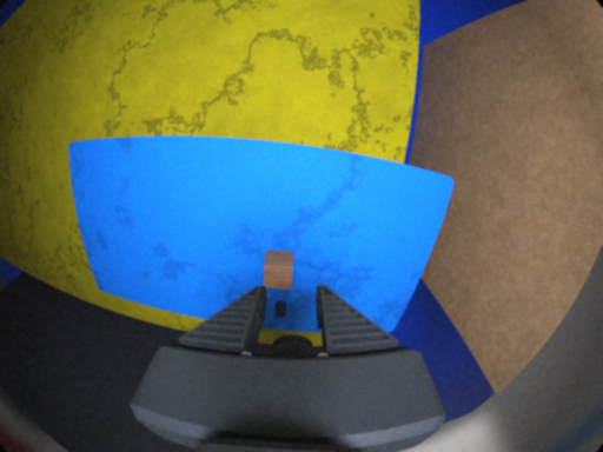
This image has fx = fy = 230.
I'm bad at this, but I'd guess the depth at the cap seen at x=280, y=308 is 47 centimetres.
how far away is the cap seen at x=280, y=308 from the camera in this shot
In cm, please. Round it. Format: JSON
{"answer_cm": 37}
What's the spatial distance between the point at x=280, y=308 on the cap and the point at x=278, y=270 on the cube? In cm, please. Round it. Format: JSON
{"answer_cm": 10}
